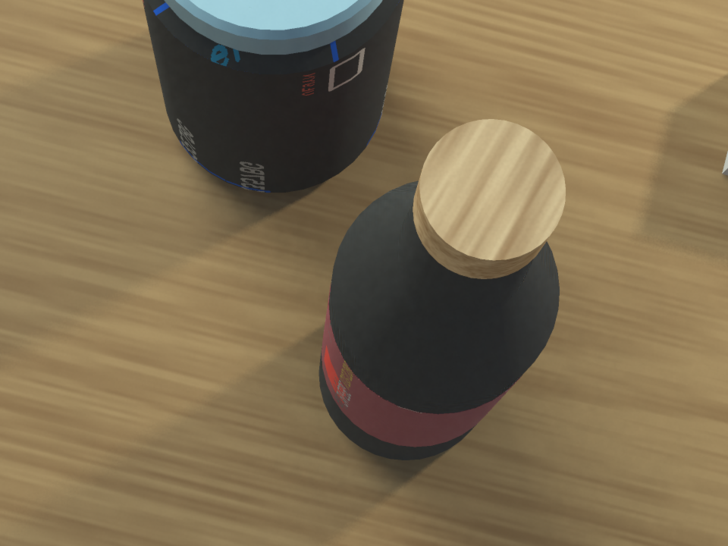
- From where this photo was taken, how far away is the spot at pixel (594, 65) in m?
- Roughly 0.57 m from the viewpoint.
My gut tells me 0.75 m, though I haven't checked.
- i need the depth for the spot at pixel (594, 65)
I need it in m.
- Depth: 0.57 m.
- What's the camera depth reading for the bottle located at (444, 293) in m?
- 0.35 m, roughly.
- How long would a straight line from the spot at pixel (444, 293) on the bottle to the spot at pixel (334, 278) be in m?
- approx 0.06 m
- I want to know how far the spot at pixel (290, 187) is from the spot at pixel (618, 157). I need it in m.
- About 0.12 m apart.
